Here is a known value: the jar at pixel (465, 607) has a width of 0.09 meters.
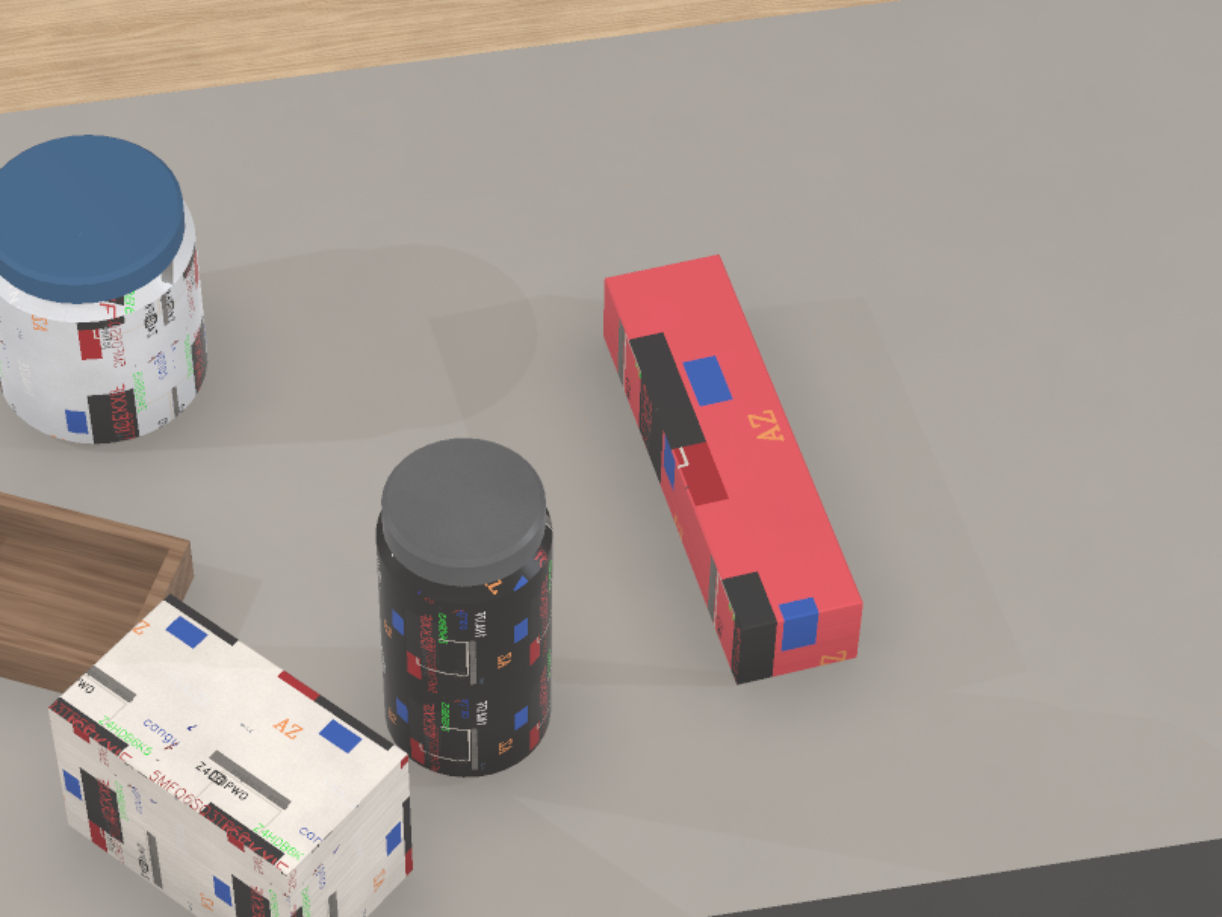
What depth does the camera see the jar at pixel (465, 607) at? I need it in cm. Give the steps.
Physical size ≈ 9.0 cm (from the question)
Edges: (380, 611), (551, 603)
Size in the image = √((551 - 380)² + (611 - 603)²) = 171 px
Focal length ≈ 3810 px
Distance from the camera = focal length × physical size / size in the image = 3810 × 9.0 / 171 = 200.5 cm
